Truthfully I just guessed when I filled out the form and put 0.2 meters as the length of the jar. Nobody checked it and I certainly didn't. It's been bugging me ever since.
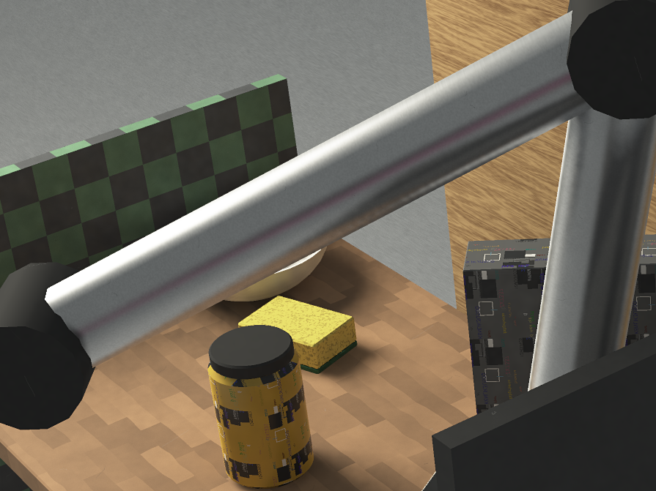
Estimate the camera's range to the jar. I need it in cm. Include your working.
True span ≈ 16.0 cm
Endpoints: (247, 326), (274, 487)
Apparent span = √((274 - 247)² + (487 - 326)²) = 163 px
Focal length ≈ 1950 px
Depth = focal length × true span / apparent span = 1950 × 16.0 / 163 = 191.4 cm
